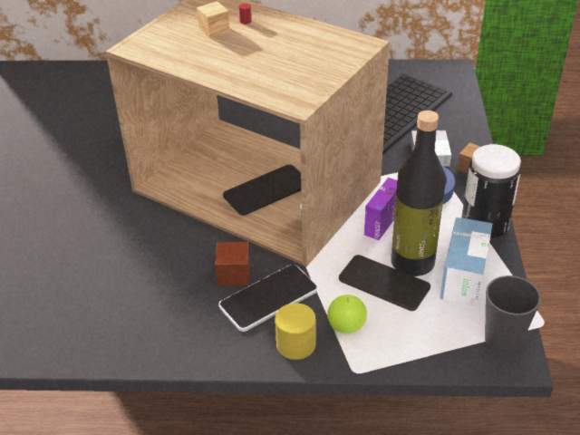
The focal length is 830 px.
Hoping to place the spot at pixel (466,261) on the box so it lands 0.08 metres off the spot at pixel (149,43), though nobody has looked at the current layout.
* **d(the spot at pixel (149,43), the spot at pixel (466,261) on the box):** 0.64 metres
